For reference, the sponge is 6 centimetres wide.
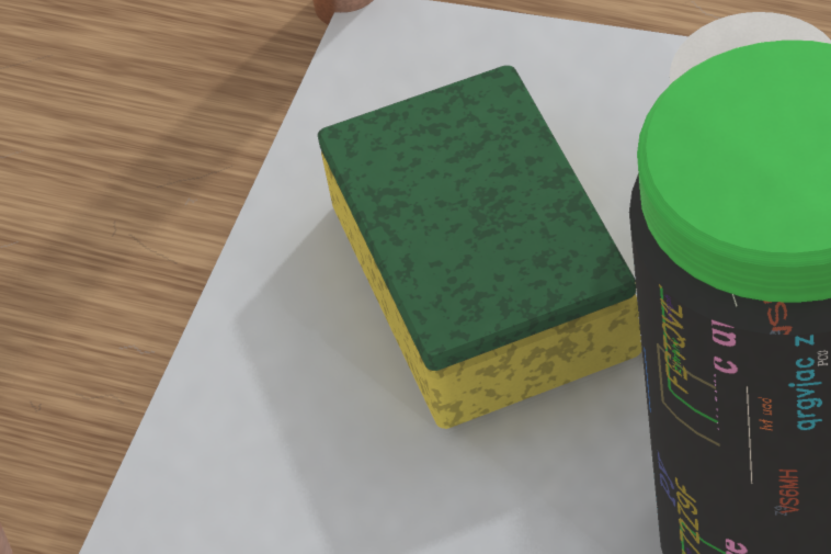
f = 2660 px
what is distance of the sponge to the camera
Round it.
Roughly 68 centimetres.
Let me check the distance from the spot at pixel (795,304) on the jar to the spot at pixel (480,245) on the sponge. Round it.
Roughly 16 centimetres.
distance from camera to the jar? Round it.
Roughly 54 centimetres.
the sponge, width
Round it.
6 centimetres.
